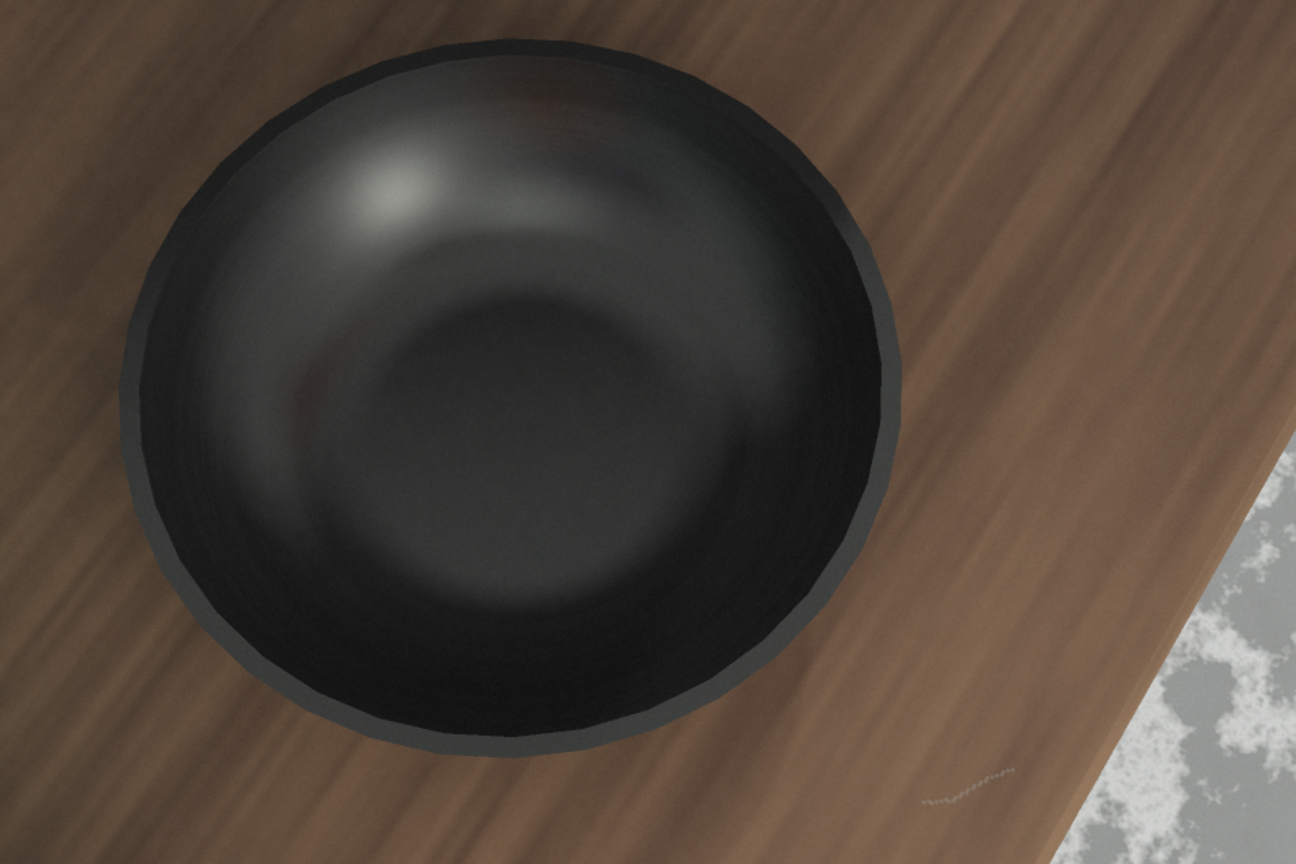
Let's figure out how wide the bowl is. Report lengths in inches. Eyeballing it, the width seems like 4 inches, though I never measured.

4.5

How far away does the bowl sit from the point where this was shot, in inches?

14.5

